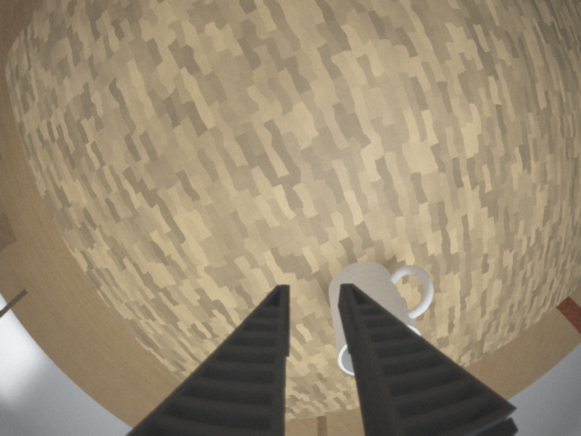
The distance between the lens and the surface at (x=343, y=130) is 22.7 cm.
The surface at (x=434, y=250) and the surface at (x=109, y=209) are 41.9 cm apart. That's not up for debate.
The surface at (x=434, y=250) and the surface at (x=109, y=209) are 41.9 cm apart.
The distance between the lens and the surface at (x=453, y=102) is 20.8 cm.
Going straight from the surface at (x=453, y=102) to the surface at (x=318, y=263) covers 24 cm.
